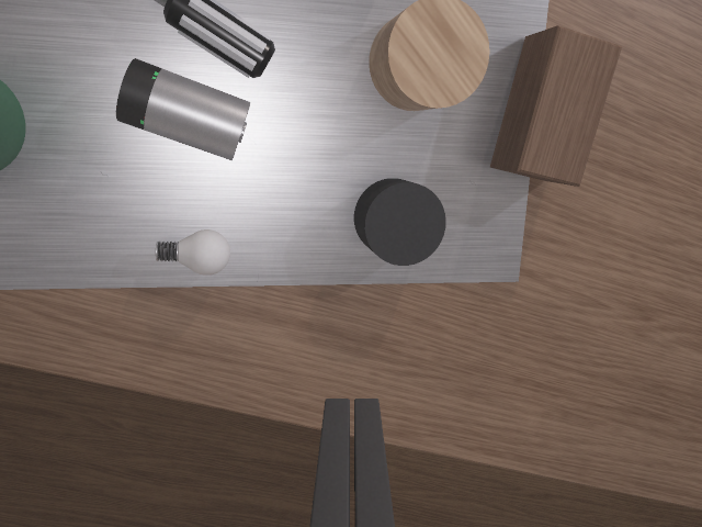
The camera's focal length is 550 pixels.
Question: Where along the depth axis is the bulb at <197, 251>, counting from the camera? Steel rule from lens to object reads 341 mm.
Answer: 341 mm

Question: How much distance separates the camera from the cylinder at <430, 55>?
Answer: 320 mm

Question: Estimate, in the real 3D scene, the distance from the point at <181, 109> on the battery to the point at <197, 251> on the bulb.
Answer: 85 mm

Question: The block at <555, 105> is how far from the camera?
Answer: 348 mm

